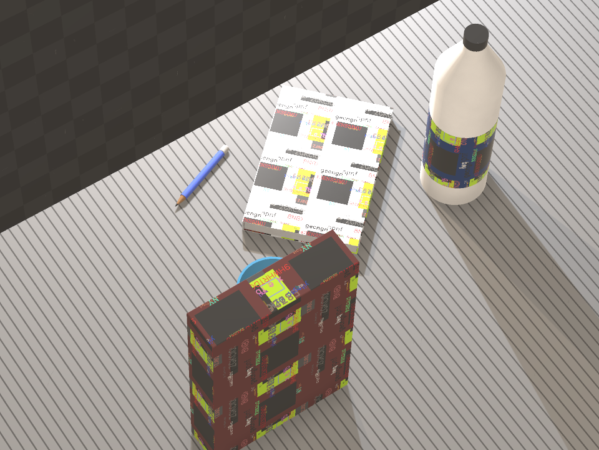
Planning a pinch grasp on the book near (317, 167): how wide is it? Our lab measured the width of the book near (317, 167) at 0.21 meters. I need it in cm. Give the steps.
Physical size = 21.0 cm (as stated)
There's nothing to calculate: the width is 21.0 cm.
